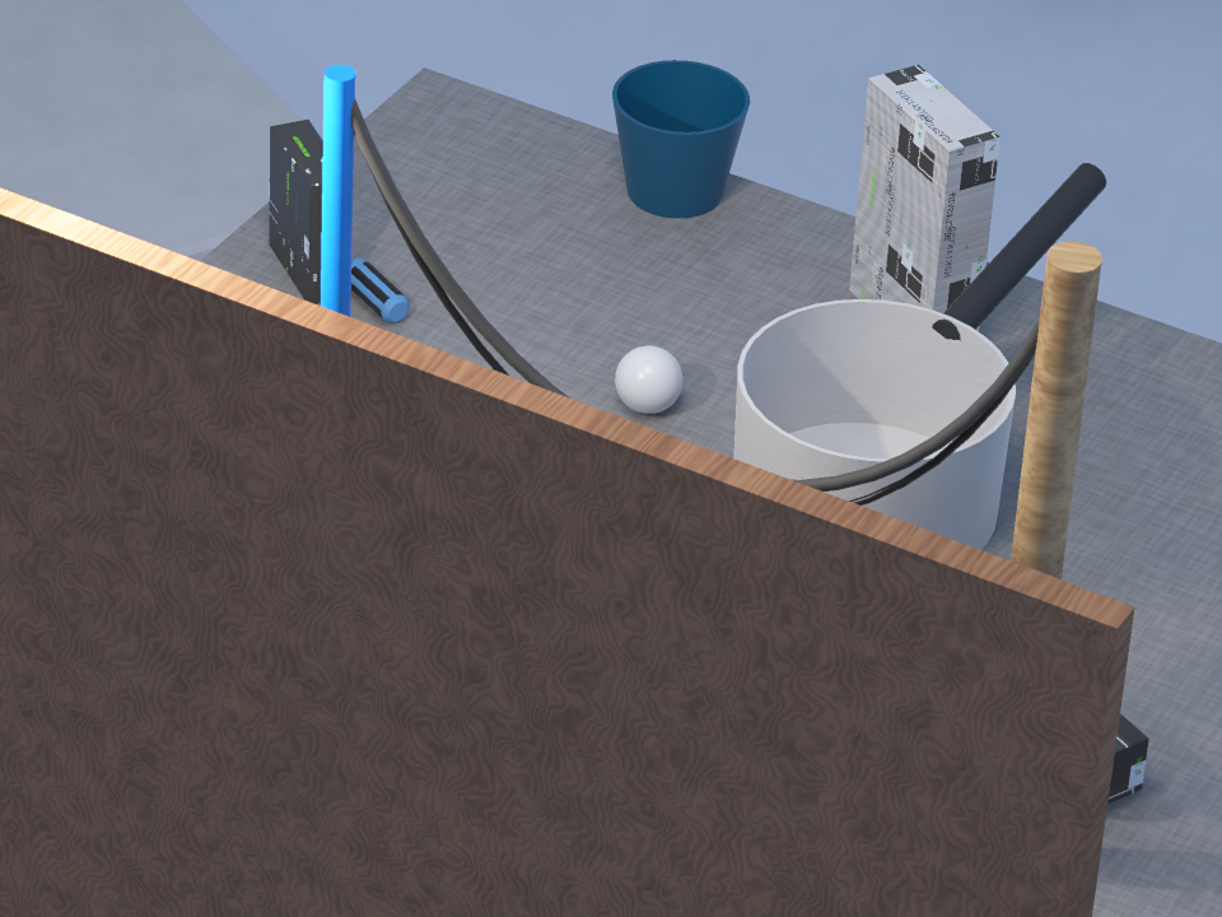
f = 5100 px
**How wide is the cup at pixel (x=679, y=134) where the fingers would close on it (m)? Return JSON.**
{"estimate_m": 0.08}

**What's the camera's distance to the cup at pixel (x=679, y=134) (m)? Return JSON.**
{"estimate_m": 3.35}

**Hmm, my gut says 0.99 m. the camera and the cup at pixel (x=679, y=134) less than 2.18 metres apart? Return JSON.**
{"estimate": false}

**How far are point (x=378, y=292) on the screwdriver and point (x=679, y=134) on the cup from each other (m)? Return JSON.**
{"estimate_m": 0.23}

